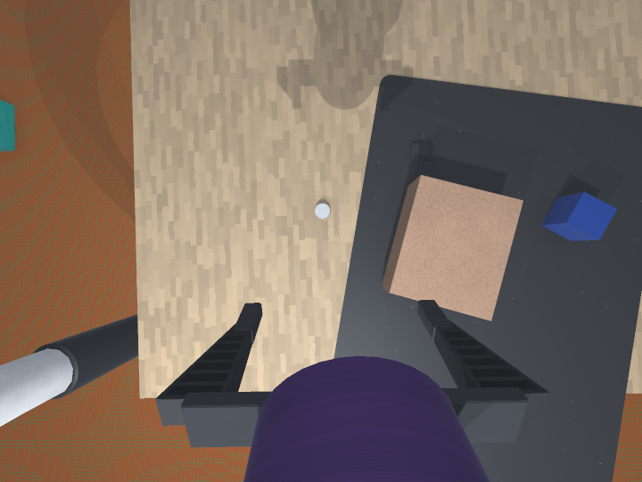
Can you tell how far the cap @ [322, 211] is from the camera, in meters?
approx. 0.453 metres
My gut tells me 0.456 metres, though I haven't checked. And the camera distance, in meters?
approx. 0.453 metres
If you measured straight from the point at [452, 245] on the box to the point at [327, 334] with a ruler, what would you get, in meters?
approx. 0.232 metres
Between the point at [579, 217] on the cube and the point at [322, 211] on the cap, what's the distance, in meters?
approx. 0.357 metres
